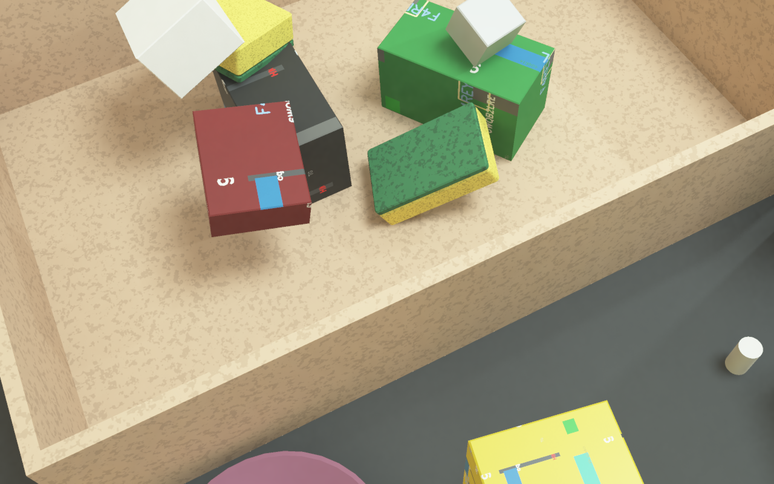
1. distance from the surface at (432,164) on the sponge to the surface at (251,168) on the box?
14.5 centimetres
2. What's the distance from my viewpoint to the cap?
55.6 centimetres
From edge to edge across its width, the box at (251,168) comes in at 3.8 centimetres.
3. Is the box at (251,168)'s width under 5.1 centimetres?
yes
